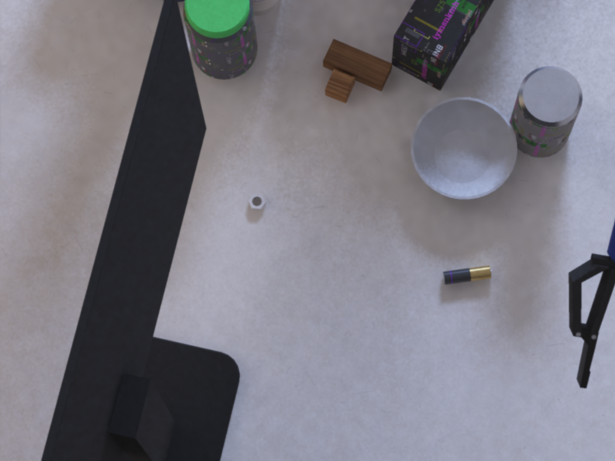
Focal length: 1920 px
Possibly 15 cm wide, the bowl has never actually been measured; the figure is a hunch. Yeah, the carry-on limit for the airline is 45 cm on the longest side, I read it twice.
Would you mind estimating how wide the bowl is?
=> Approximately 11 cm.
